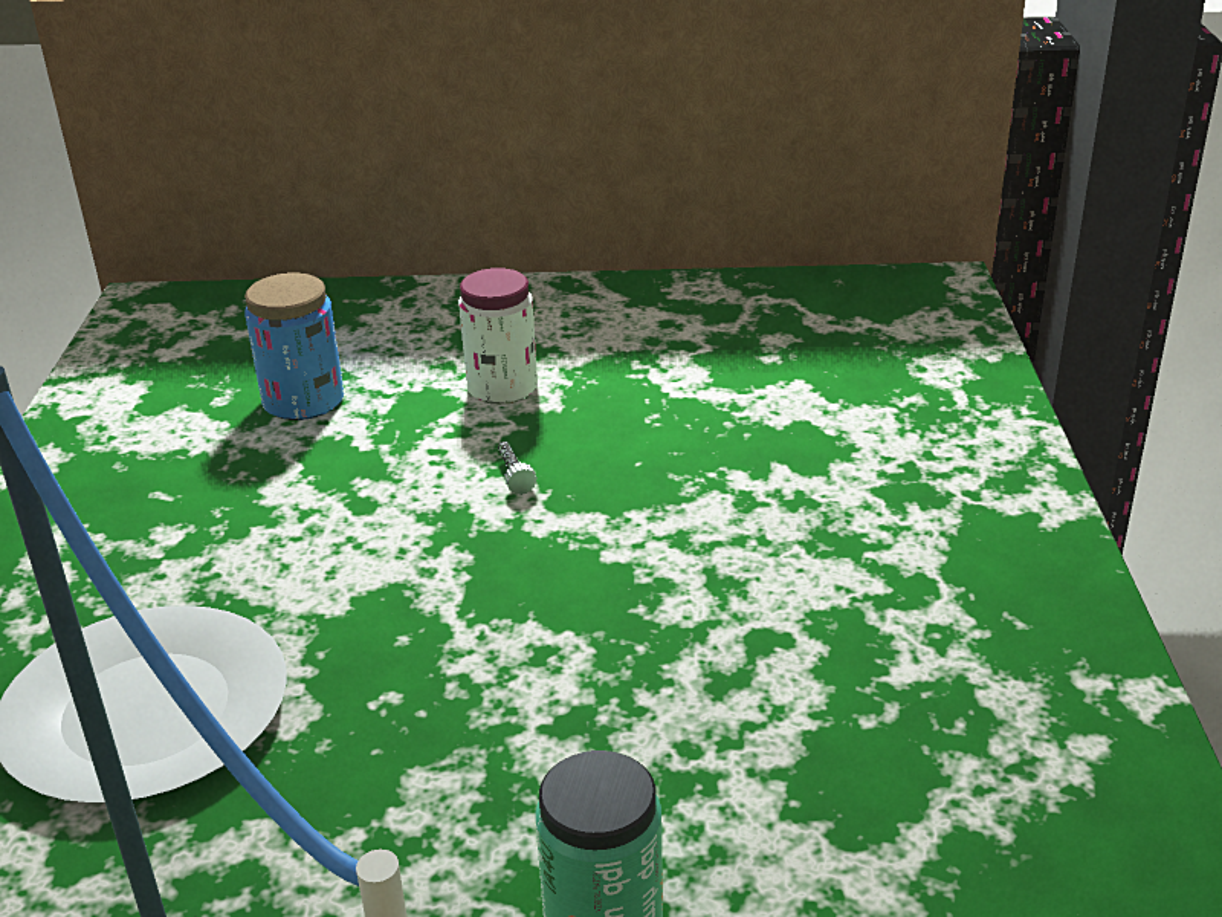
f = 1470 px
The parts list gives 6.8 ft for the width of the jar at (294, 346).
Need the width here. I think there's been a mix-up: it looks like 0.3 ft, not 6.8 ft.
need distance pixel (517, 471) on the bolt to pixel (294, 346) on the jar 0.9 ft
